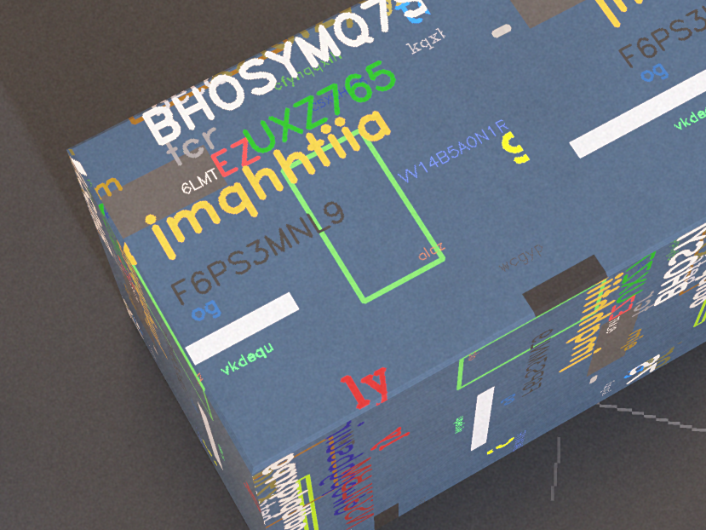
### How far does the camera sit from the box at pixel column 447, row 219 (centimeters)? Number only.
30.6

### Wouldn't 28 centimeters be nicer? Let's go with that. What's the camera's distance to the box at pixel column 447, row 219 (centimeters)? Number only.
30.6

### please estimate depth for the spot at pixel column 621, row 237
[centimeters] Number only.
30.4

